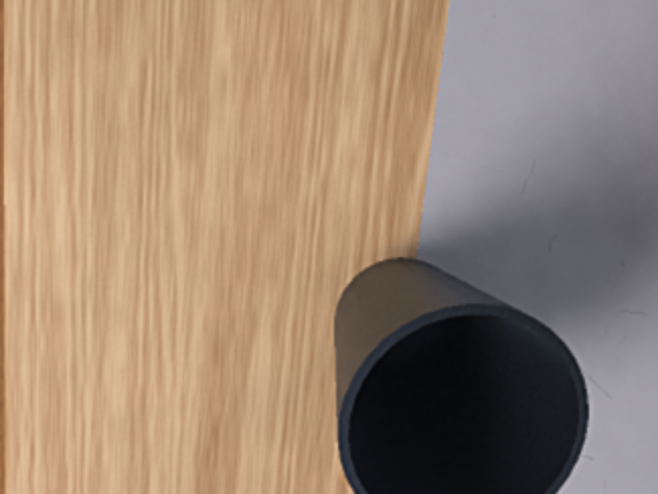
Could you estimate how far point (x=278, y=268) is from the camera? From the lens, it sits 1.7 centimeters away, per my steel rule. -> Roughly 33.2 centimeters. The 1.7 centimeters figure must have the wrong number or unit.
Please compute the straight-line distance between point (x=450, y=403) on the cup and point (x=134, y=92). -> ~15.6 centimeters
